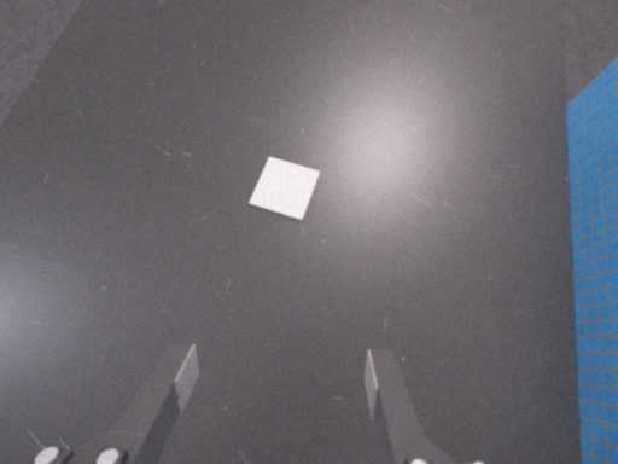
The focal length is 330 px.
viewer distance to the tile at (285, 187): 0.398 meters.
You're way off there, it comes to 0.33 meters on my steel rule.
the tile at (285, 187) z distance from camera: 0.33 meters.
